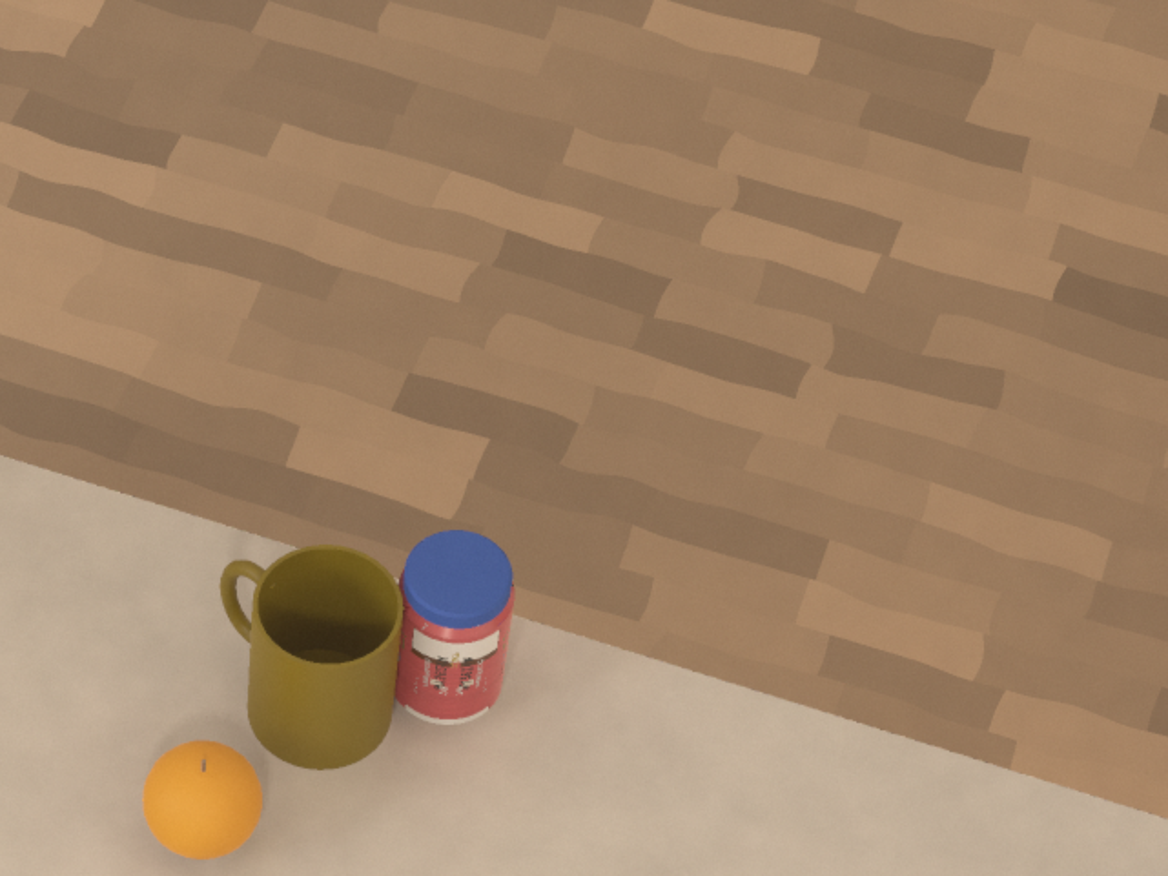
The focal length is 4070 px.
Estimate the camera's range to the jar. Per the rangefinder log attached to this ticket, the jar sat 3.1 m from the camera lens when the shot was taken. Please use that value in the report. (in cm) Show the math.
Depth ≈ 310.0 cm (as stated)
Answer: 310.0 cm
